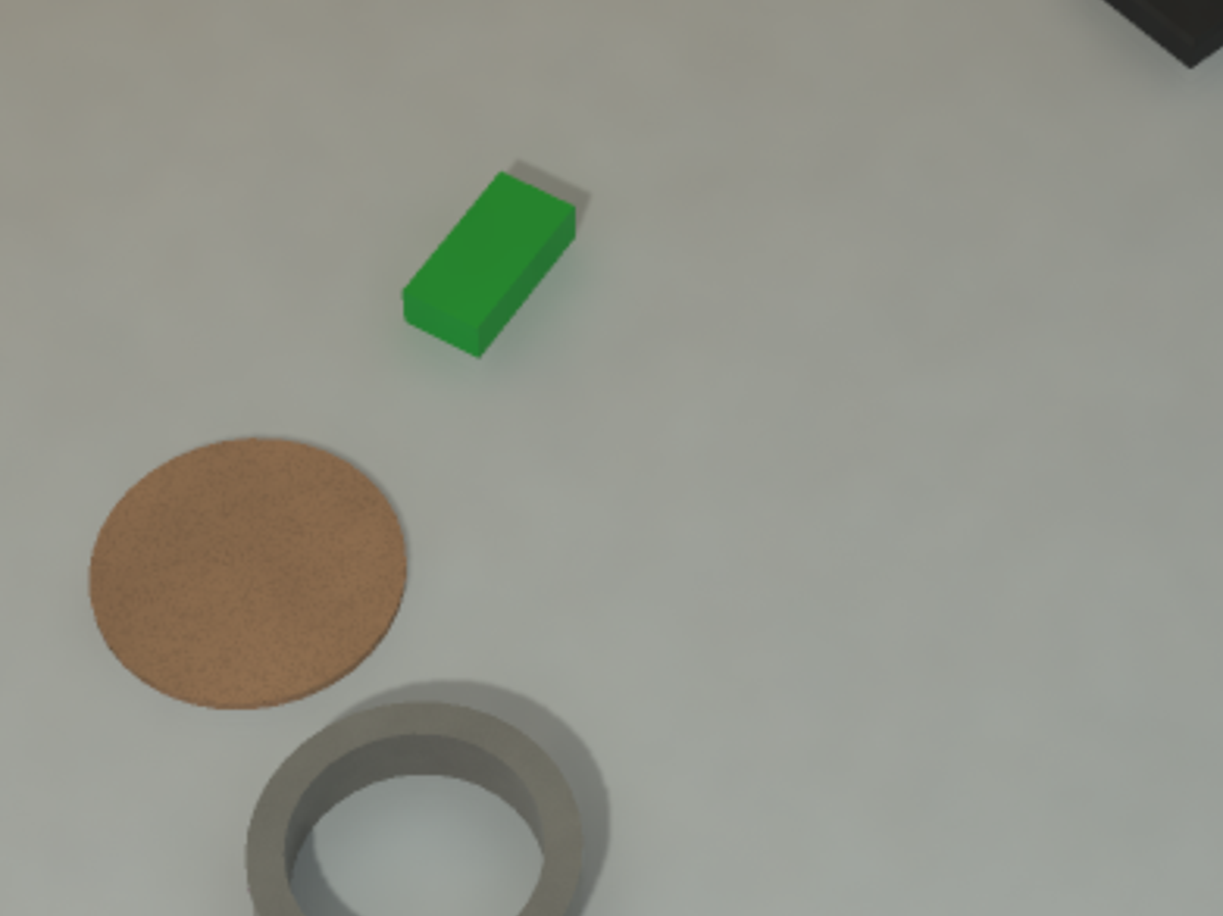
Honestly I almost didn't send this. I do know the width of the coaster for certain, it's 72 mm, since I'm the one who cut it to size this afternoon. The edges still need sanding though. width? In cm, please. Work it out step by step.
Physical size = 7.2 cm (given)
So the width is 7.2 cm.
